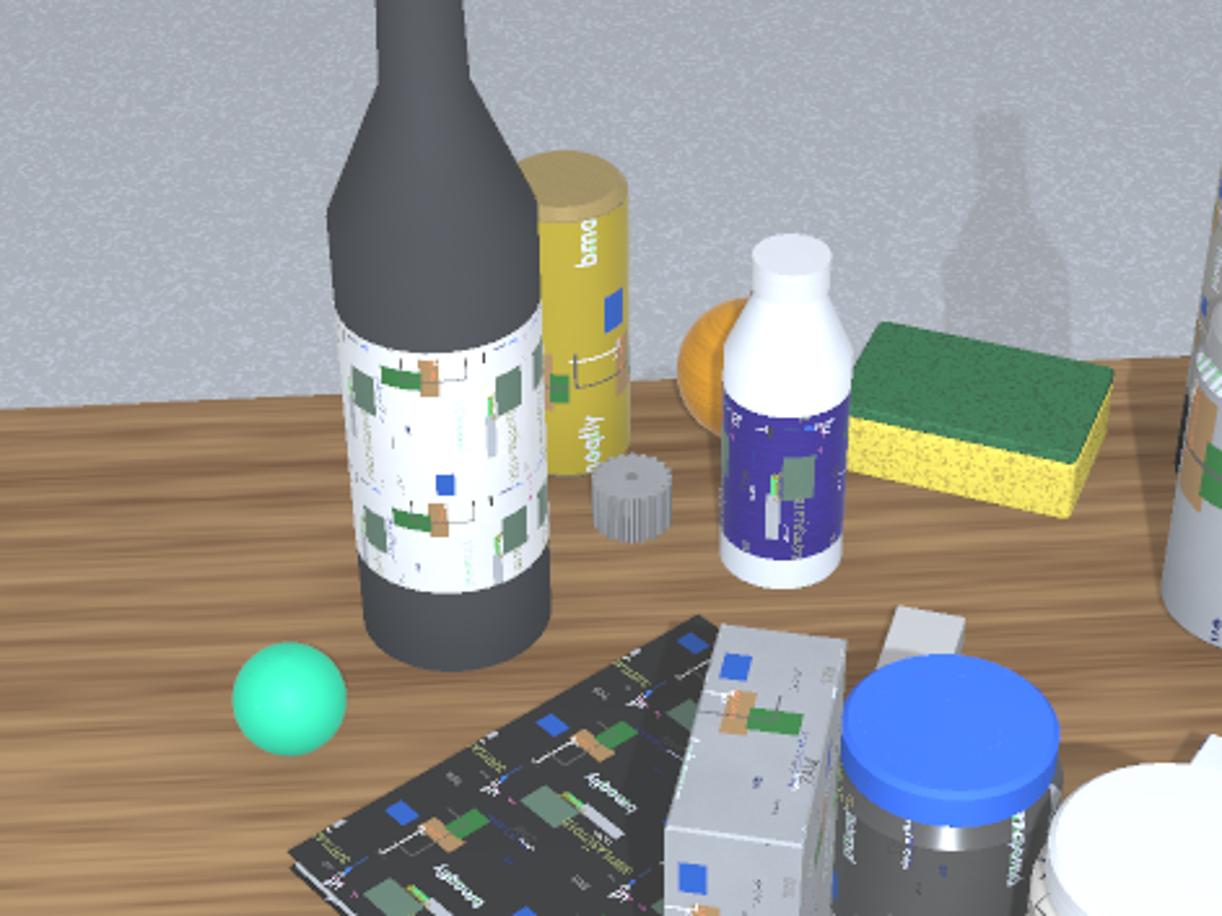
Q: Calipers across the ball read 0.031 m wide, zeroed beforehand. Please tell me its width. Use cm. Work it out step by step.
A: Real size ≈ 3.1 cm (as stated)
There's nothing to calculate: the width is 3.1 cm.
